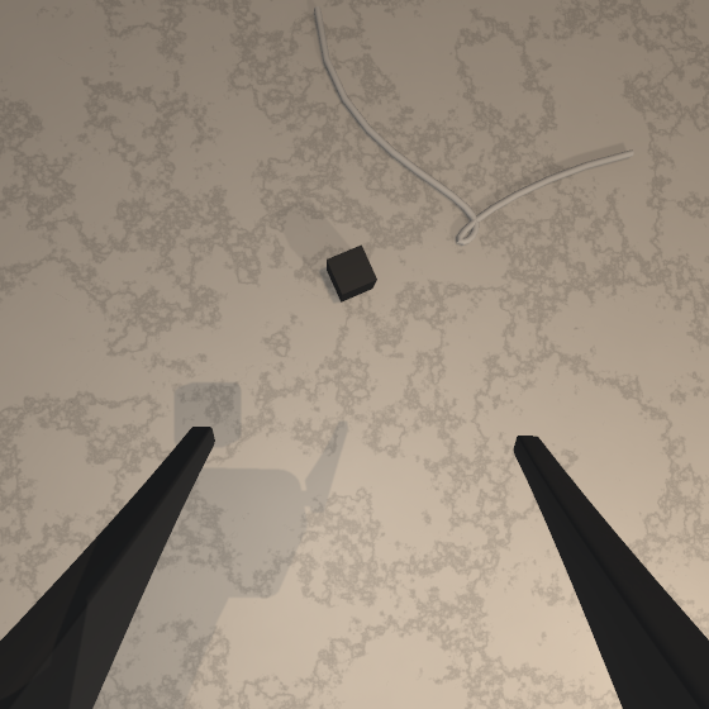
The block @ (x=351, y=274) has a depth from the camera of 30.5 cm.
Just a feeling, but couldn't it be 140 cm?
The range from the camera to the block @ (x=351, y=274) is 30.5 cm.
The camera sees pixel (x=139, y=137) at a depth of 33.2 cm.
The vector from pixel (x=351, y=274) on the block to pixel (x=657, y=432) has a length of 33.1 cm.
